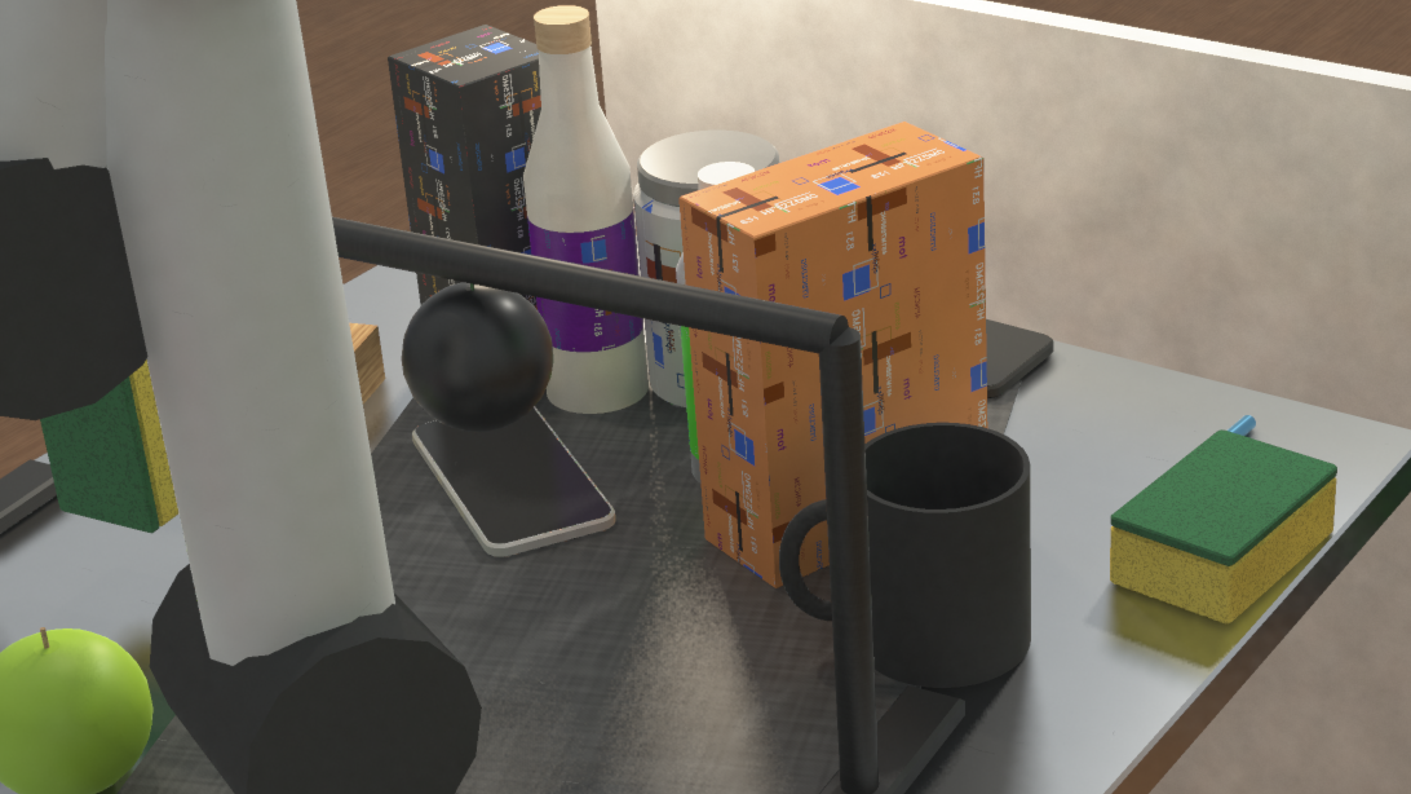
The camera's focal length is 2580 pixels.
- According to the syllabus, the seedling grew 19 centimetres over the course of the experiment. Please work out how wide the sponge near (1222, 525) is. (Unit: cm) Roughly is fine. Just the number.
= 8
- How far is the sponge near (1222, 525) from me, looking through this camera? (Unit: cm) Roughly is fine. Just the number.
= 128
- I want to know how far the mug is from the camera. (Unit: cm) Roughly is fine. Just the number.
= 120
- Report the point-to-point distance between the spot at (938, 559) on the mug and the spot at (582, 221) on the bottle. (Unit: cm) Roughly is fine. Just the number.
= 35
